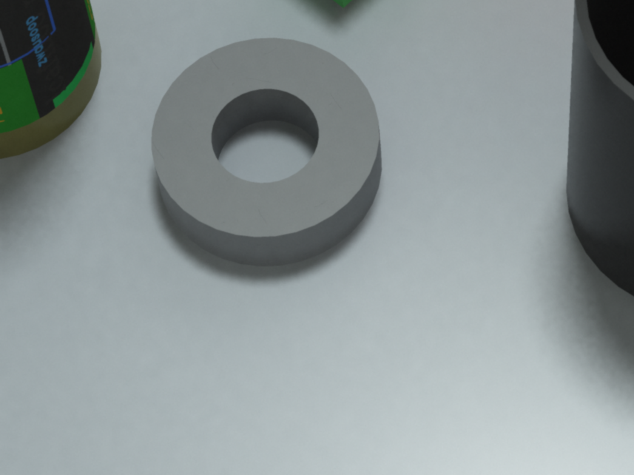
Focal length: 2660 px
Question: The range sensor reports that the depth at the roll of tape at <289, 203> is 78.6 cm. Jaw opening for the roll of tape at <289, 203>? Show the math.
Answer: Depth ~ 78.6 cm, as given
Edges: (156, 174), (378, 129)
Size in the image = sqrt((378 - 156)**2 + (174 - 129)**2) = 227 px
True size = depth * size in the image / focal length = 78.6 * 227 / 2660 = 6.7 cm
